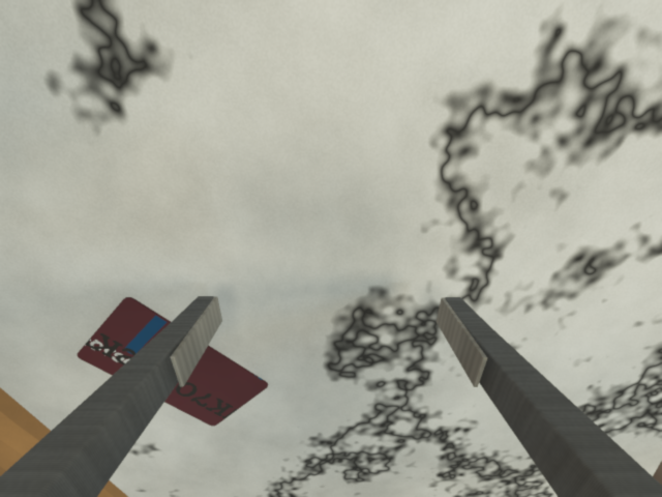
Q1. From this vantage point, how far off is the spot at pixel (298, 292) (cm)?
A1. 11.7 cm

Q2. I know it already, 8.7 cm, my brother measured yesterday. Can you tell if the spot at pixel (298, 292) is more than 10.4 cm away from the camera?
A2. no

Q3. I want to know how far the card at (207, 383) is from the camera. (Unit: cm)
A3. 10.4 cm

